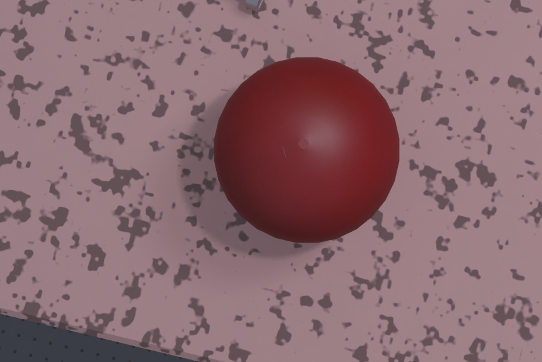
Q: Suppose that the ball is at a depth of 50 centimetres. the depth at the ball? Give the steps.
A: Depth ≈ 50.0 cm (your figure)
So the depth is 50.0 cm.
